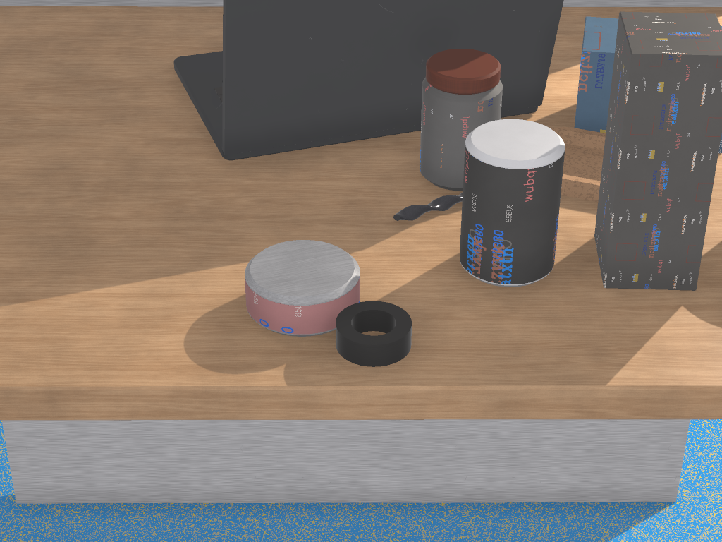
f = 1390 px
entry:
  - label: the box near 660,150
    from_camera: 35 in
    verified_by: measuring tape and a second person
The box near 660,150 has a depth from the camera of 35 in.
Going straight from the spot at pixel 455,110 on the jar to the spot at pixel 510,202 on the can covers 5.3 in.
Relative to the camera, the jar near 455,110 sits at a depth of 40.1 in.
